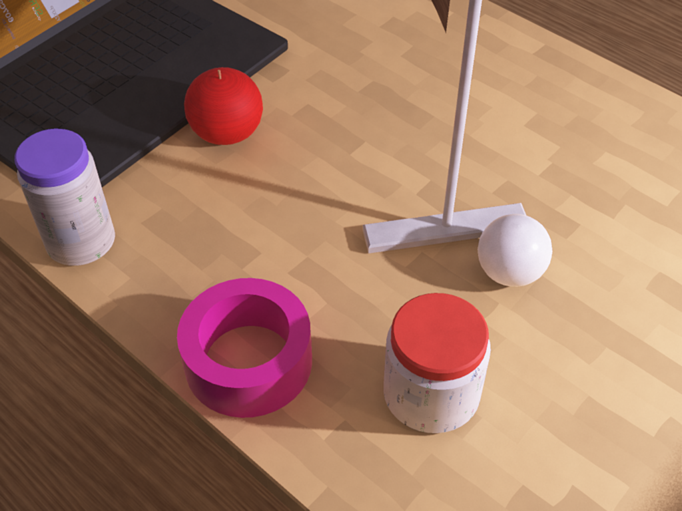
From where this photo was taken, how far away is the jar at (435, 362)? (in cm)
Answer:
69.5 centimetres
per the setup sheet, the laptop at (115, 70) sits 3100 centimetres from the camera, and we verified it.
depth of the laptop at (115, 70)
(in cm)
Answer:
That 3100 centimetres doesn't fit this picture. I'd estimate 104.2 centimetres.
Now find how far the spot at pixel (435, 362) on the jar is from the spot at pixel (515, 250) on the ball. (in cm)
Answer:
16.6 centimetres
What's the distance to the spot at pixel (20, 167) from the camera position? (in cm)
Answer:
78.8 centimetres
